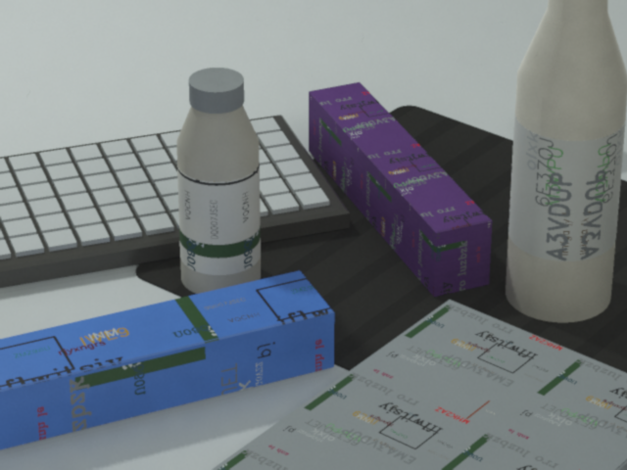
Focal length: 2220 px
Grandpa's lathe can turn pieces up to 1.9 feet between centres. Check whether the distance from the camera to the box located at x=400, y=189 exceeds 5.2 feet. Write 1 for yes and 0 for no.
0
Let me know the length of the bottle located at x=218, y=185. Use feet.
Roughly 0.4 feet
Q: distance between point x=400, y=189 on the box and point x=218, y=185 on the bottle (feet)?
Roughly 0.4 feet
